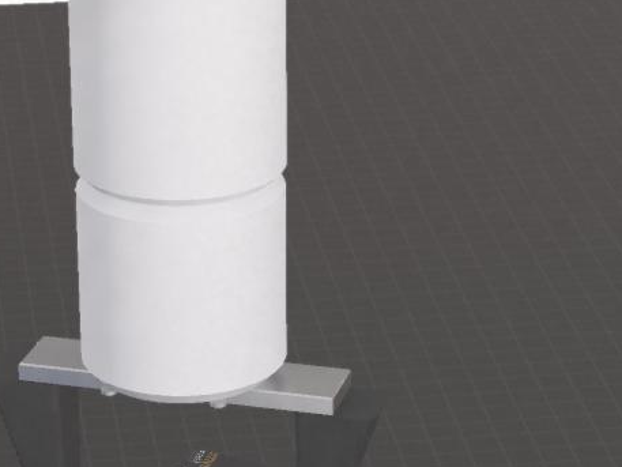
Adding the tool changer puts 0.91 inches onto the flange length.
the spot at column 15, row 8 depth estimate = 185.4 inches.
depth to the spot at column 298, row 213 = 154 inches.
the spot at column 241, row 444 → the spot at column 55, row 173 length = 34 inches.
